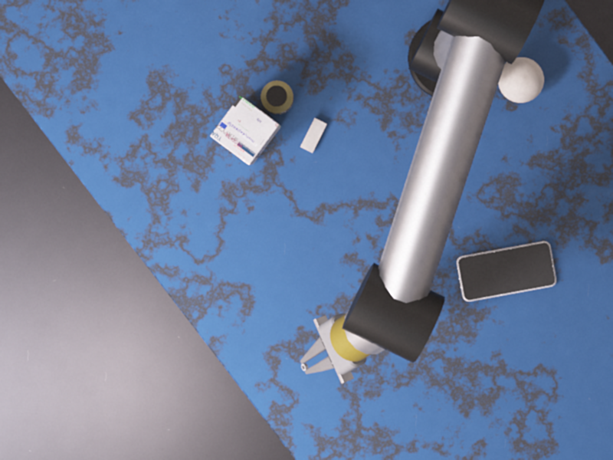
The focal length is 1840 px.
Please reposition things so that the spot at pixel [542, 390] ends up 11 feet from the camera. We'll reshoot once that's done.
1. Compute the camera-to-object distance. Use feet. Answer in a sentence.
The range from the camera to the spot at pixel [542, 390] is 9 feet.
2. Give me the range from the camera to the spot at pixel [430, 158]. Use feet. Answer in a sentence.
Relative to the camera, the spot at pixel [430, 158] sits at a depth of 7.6 feet.
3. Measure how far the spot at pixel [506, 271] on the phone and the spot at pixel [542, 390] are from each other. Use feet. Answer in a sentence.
The straight-line distance between the spot at pixel [506, 271] on the phone and the spot at pixel [542, 390] is 0.6 feet.
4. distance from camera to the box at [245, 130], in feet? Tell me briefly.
The depth of the box at [245, 130] is 8.4 feet.
